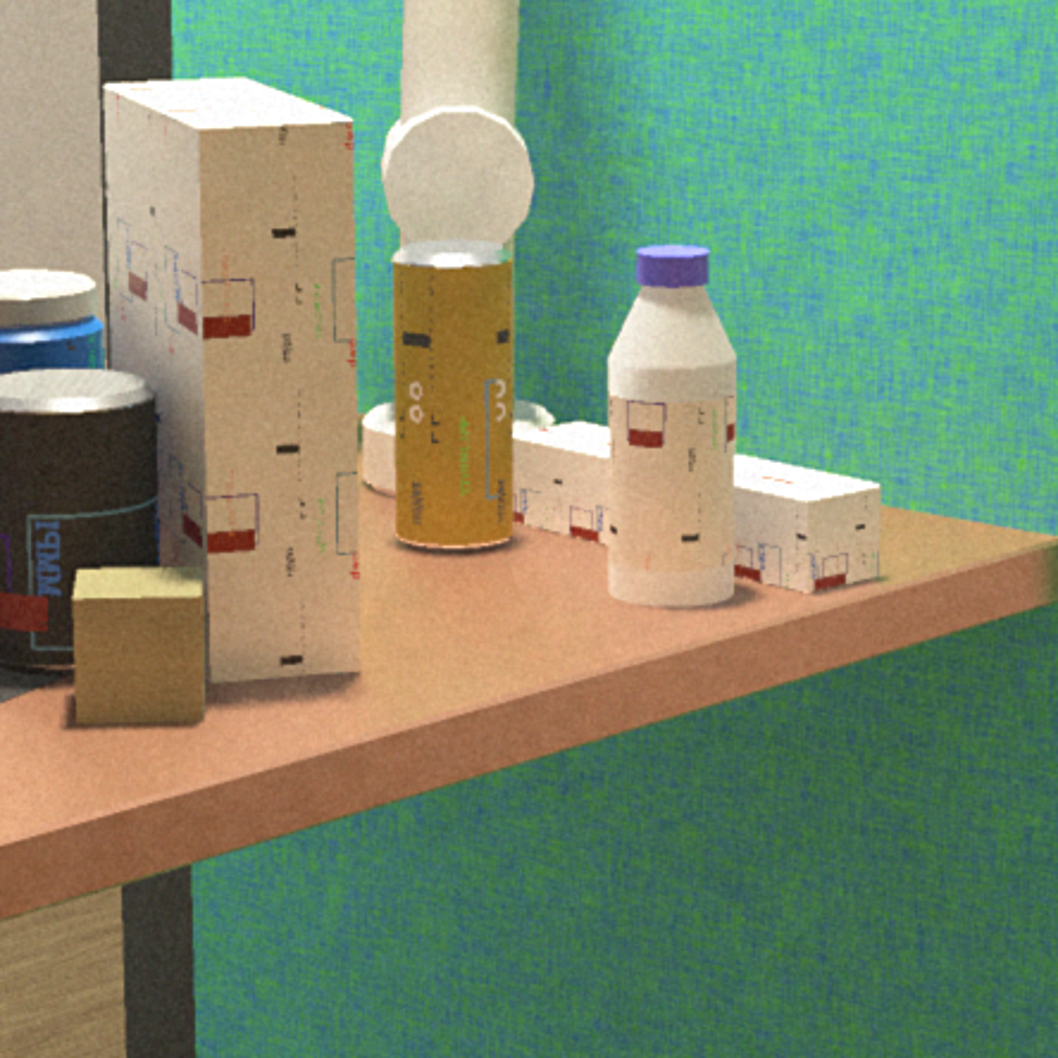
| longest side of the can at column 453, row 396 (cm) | 14 |
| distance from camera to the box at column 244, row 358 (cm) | 145 |
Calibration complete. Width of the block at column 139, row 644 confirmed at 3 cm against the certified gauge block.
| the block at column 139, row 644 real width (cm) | 3 |
